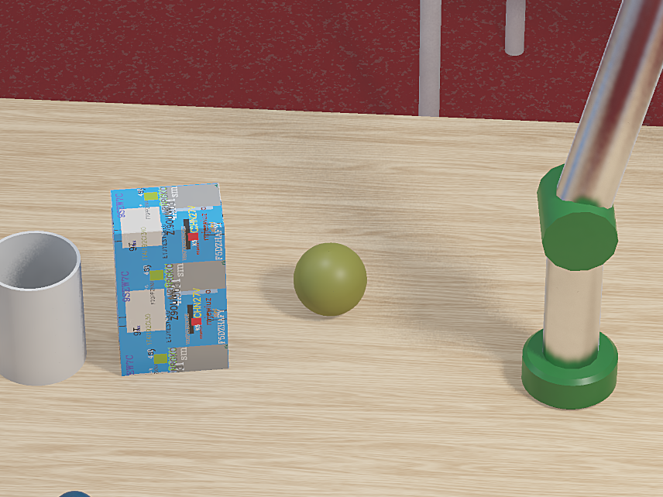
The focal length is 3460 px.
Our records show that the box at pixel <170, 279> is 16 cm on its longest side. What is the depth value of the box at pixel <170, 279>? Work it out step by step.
Actual span = 16.0 cm, as given
Edge pixels: (165, 186), (176, 372)
Apparent span = √((176 - 165)² + (372 - 186)²) = 186 px
Distance = focal length × actual span / apparent span = 3460 × 16.0 / 186 = 297.6 cm
